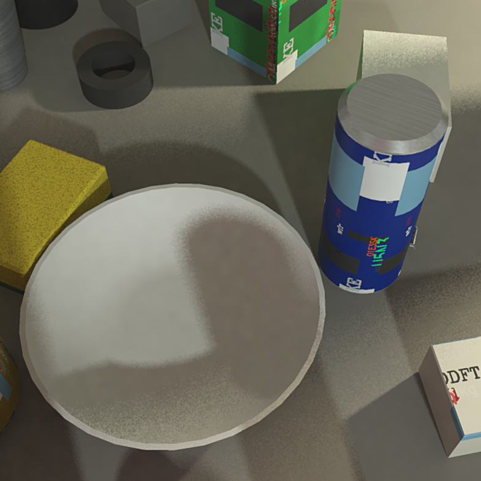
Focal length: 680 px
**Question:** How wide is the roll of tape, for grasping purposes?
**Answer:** Around 52 millimeters across.

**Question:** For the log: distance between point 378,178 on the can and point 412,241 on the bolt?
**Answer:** Looks like 122 millimeters.

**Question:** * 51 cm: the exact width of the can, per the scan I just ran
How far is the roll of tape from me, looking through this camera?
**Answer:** Around 520 millimeters.

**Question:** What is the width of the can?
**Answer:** 51 cm can't be right. It looks like about 51 millimeters.

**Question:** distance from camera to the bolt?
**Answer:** Depth: 438 millimeters.

